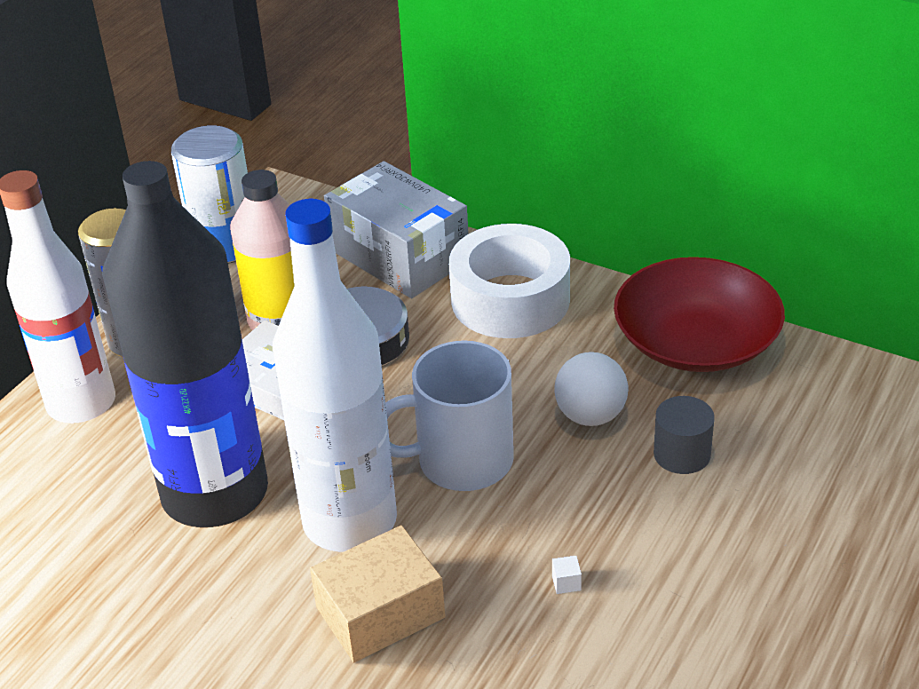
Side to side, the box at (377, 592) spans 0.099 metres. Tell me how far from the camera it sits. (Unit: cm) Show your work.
Actual size = 9.9 cm (as stated)
Endpoints: (324, 618), (431, 565)
Size in the image = √((431 − 324)² + (618 − 565)²) = 119 px
Focal length ≈ 1480 px
Depth = focal length × actual size ÷ size in the image = 1480 × 9.9 ÷ 119 = 123.1 cm
